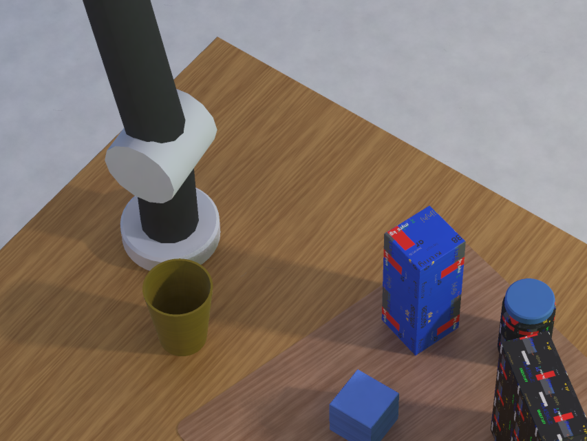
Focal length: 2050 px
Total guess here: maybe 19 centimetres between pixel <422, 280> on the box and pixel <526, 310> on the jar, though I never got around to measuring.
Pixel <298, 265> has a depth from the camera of 277 centimetres.
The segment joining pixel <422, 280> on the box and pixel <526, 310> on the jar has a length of 14 centimetres.
